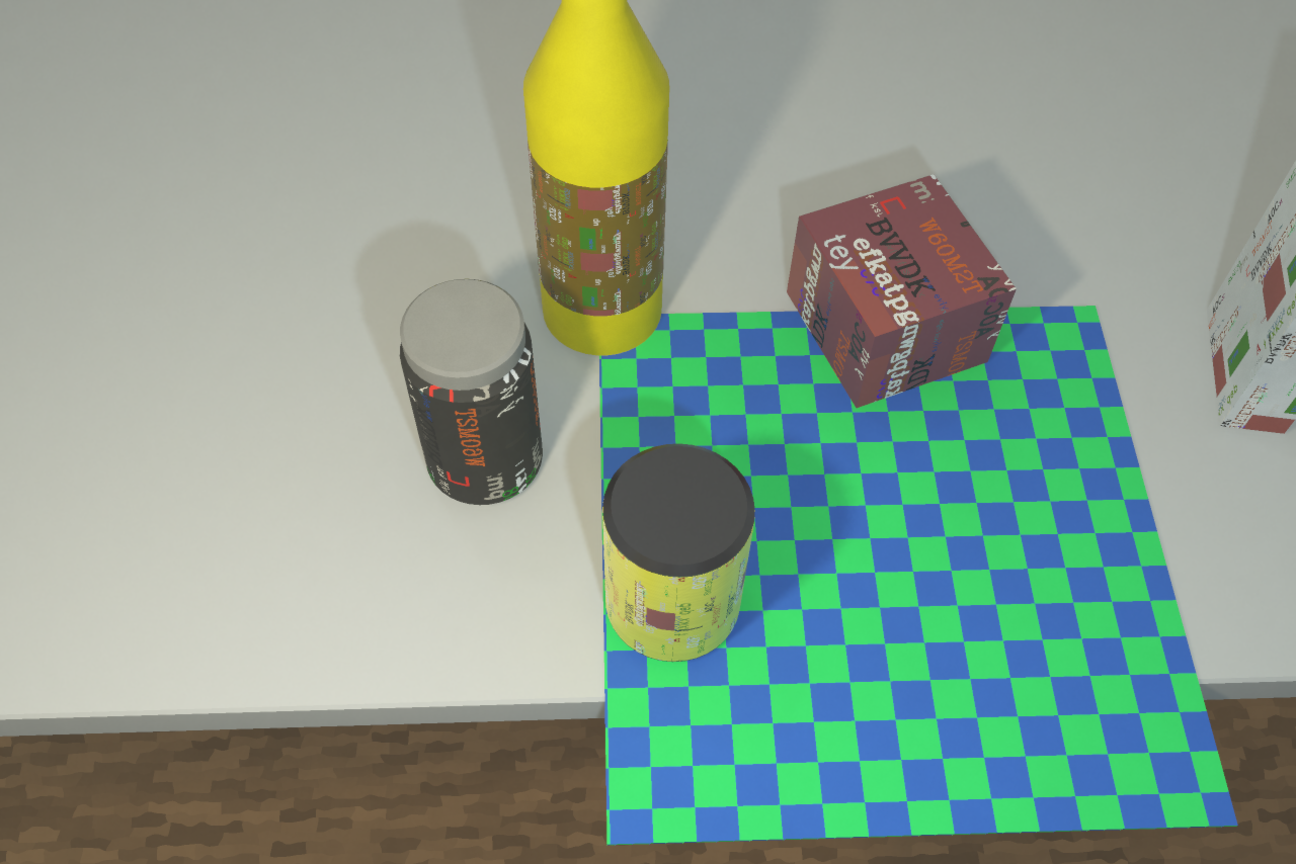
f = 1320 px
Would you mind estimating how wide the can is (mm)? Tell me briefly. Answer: 69 mm wide.
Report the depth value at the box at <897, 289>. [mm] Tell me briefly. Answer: It's roughly 758 mm from the lens.
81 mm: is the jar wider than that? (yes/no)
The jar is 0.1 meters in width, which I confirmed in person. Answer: yes
